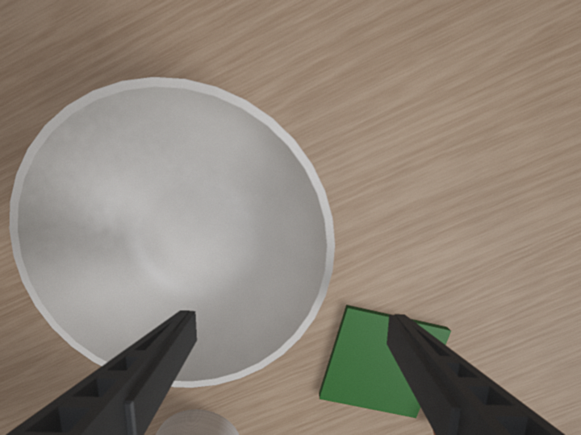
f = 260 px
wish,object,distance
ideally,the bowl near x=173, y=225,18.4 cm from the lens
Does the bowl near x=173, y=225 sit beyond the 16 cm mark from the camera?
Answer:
no
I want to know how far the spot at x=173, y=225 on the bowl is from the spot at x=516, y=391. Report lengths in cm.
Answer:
about 22.2 cm
